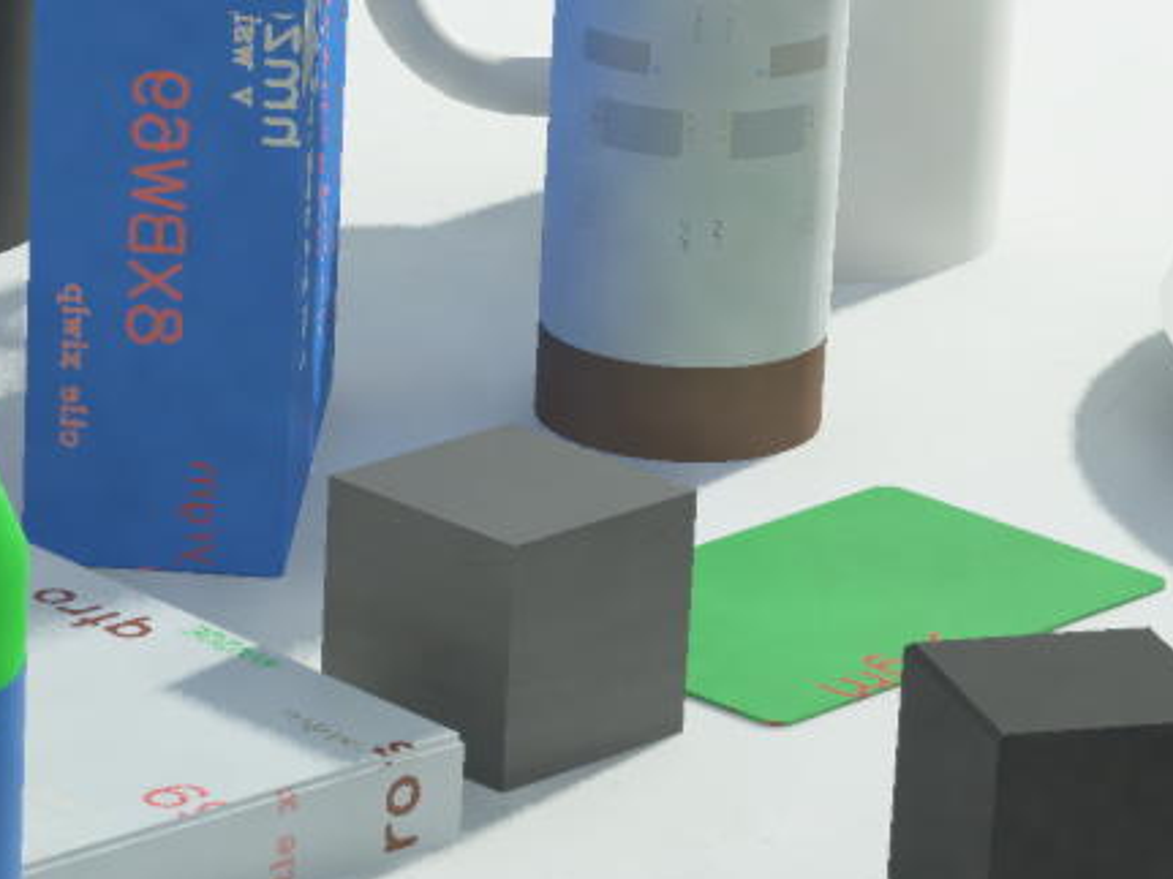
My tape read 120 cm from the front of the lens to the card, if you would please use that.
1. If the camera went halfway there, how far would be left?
60 cm
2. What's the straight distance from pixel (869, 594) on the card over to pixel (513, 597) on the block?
11.8 cm
